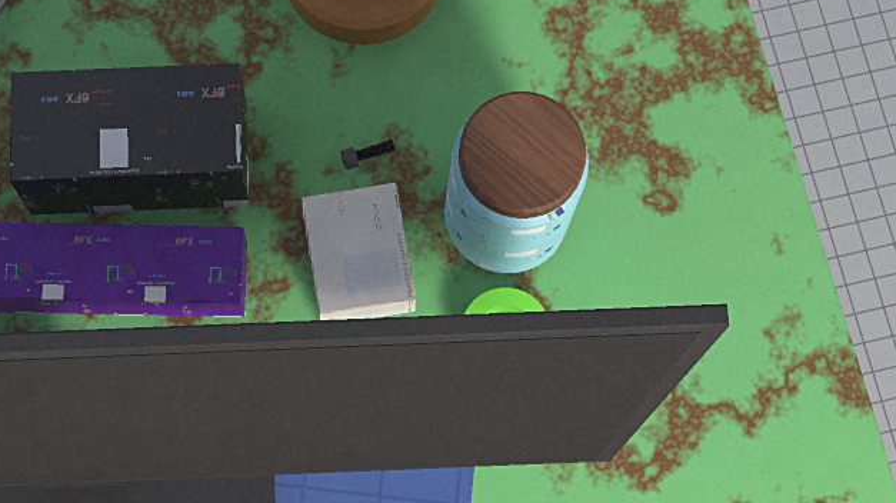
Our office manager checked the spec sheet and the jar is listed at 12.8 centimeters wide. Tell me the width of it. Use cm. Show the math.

True size = 12.8 cm (from the question)
So the width is 12.8 cm.
